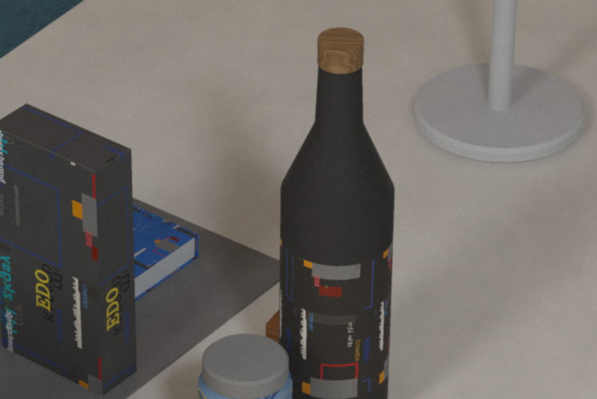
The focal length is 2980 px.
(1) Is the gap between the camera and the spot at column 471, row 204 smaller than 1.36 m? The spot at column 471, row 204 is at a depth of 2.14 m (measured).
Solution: no
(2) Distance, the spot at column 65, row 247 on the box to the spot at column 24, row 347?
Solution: 0.11 m
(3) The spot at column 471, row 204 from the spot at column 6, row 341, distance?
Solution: 0.37 m
